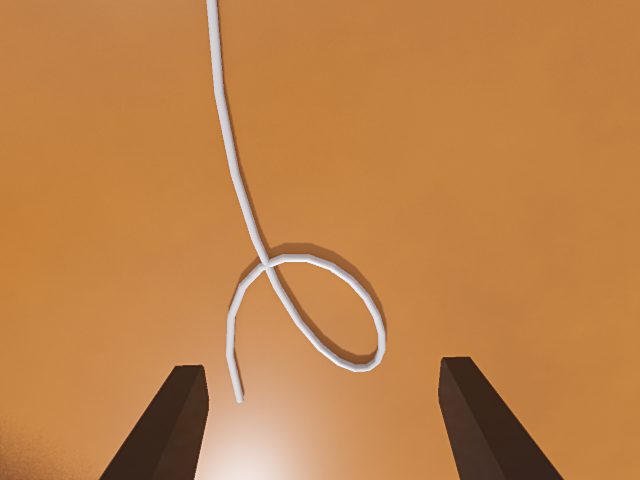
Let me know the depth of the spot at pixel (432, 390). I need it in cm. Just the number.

24.6

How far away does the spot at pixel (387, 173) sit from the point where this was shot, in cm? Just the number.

20.2

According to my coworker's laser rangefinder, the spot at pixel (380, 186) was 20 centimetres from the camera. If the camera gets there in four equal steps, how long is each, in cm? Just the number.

5

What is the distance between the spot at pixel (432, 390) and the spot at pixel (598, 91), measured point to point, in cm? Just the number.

15.3

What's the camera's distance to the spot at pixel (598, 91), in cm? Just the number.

18.8

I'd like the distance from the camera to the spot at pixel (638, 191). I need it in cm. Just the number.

20.4

